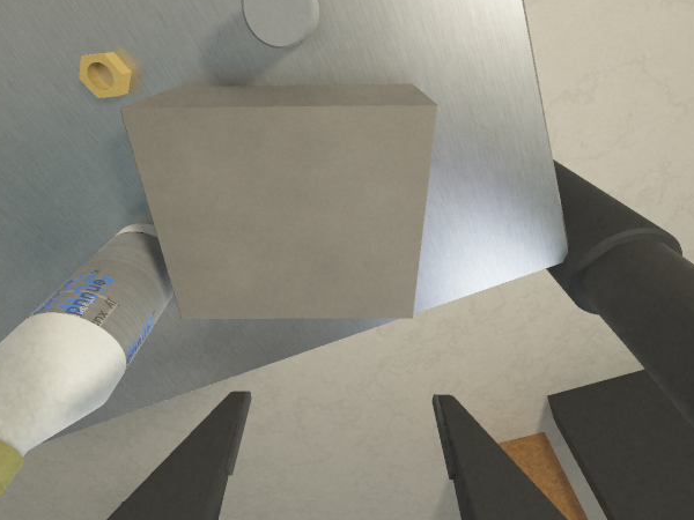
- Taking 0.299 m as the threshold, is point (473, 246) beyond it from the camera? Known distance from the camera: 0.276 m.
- no
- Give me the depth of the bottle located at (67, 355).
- 0.168 m
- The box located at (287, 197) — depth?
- 0.181 m
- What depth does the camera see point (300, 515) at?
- 1.788 m
